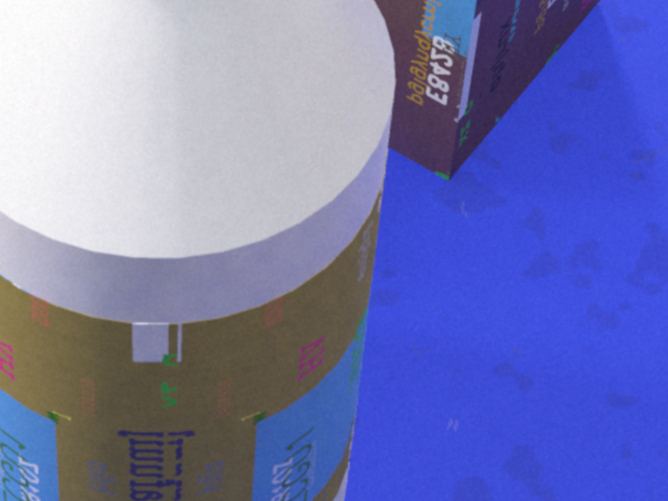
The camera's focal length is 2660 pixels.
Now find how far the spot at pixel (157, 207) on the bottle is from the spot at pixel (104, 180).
0.008 metres.
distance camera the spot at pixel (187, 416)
0.381 metres.
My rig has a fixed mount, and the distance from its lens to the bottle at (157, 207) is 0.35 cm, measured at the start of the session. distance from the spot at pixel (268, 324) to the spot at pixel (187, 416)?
0.022 metres.
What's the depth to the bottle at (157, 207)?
I think there's been a mix-up: it looks like 0.346 metres, not 0.35 cm.
